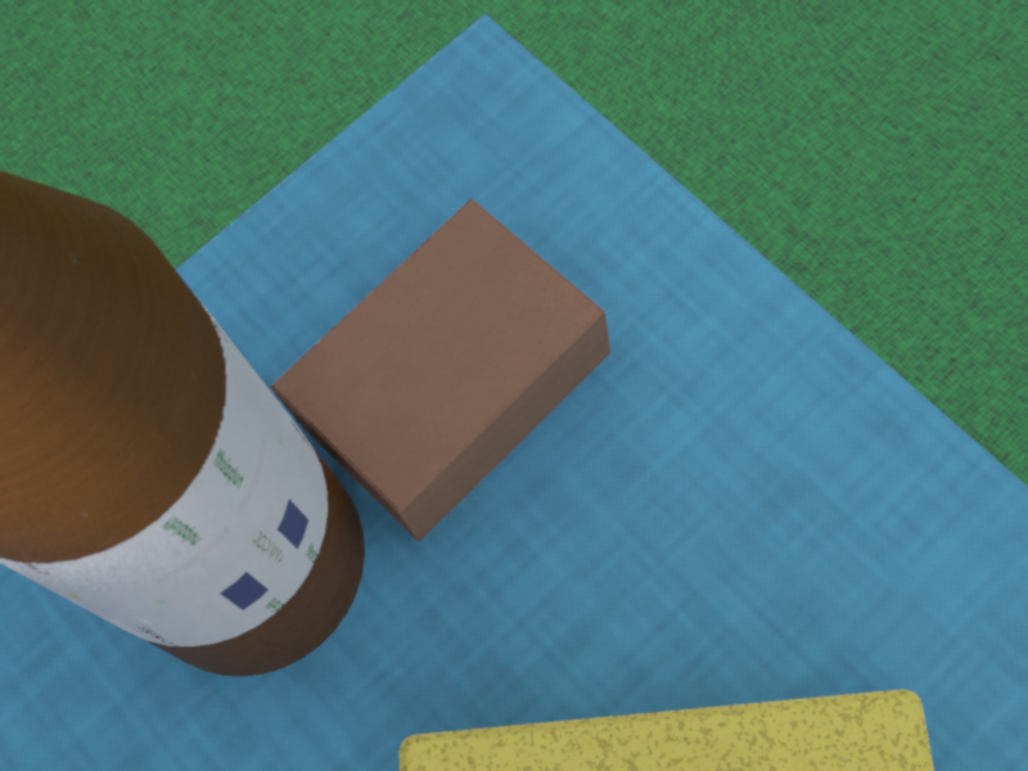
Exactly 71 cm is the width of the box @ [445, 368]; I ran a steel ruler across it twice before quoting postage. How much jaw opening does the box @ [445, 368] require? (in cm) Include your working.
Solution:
71 cm can't be right, so I'll go by the picture.
Depth ≈ 34.5 cm
Edges: (342, 466), (547, 264)
Size in the image = √((547 - 342)² + (466 - 264)²) = 288 px
Focal length ≈ 1420 px
Physical size = depth × size in the image / focal length = 34.5 × 288 / 1420 = 7.0 cm
